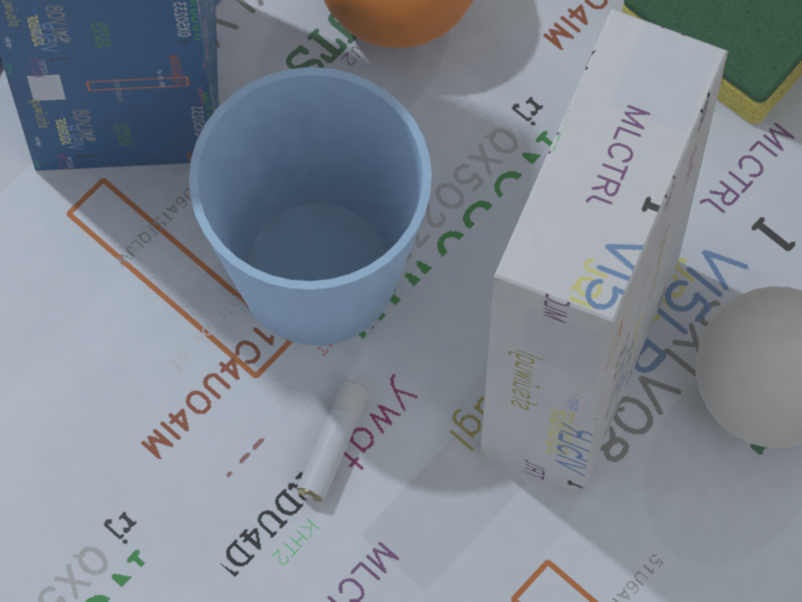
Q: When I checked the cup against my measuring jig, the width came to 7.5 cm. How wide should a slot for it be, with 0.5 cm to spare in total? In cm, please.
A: 8 cm
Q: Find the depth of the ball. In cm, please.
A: 87.2 cm
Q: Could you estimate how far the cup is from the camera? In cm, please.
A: 94.6 cm
